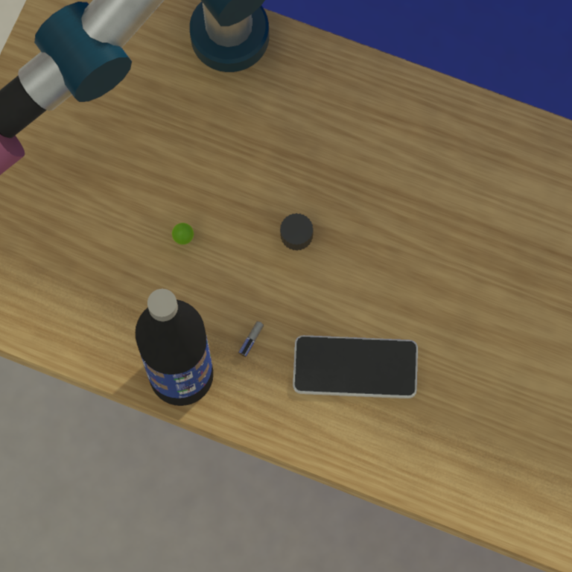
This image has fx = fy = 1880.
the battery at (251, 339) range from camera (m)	2.22
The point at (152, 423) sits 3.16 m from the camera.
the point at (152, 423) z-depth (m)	3.16
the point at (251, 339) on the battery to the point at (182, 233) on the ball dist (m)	0.15
